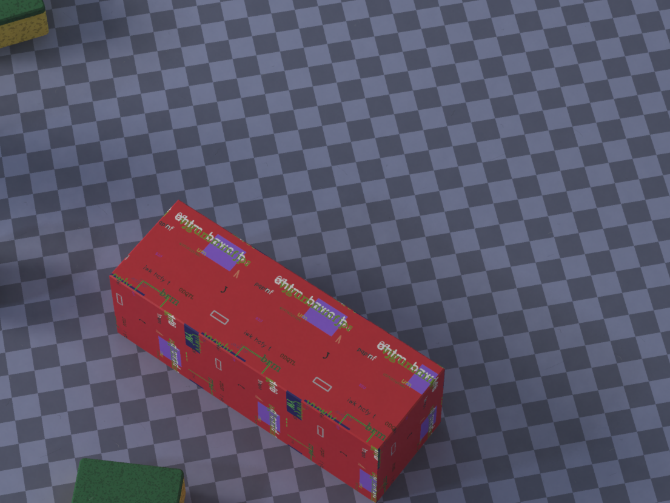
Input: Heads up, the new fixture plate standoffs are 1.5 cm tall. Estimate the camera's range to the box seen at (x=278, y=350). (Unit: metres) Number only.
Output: 1.38
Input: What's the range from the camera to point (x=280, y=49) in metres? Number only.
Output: 1.58
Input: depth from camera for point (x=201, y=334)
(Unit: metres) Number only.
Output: 1.39
